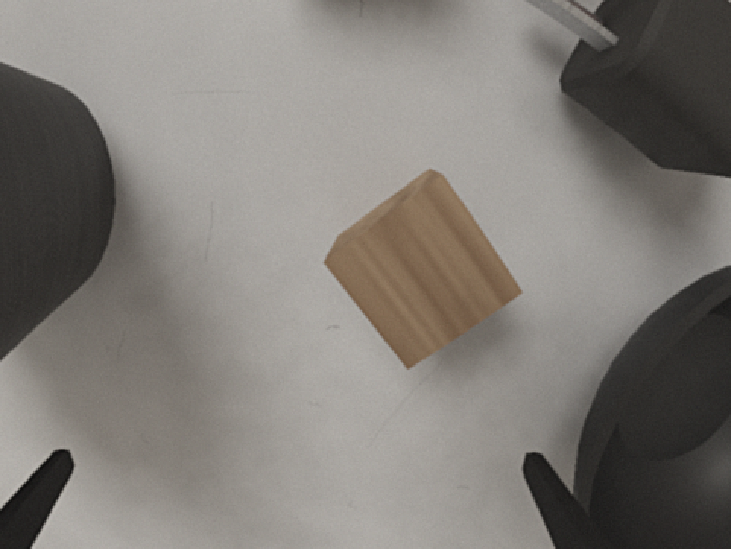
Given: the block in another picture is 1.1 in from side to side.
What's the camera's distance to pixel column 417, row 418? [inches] around 4.4 in
